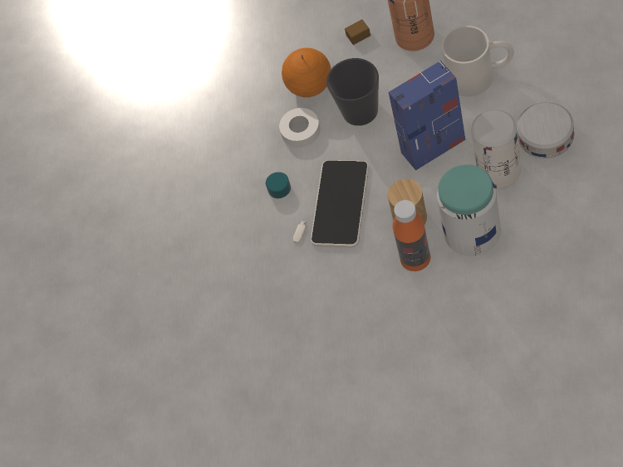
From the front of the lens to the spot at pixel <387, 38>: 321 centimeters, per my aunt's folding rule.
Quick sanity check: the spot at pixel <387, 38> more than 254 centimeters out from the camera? yes
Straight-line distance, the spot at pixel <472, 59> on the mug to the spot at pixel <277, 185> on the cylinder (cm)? approx. 45 centimeters
